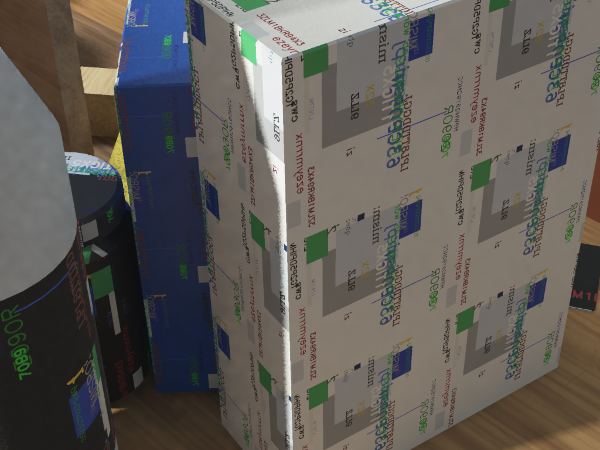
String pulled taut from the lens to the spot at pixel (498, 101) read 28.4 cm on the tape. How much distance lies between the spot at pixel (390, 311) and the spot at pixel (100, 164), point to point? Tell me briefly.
It comes to 10.3 cm.
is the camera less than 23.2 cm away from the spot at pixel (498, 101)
no
